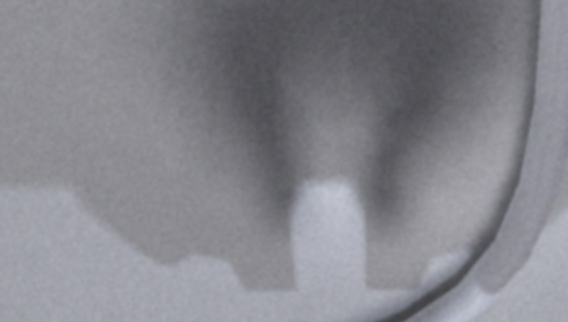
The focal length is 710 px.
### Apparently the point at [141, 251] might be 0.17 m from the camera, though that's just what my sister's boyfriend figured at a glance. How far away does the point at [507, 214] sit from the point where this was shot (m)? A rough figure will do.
It's 0.11 m away.

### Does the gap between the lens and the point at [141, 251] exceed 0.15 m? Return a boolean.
False

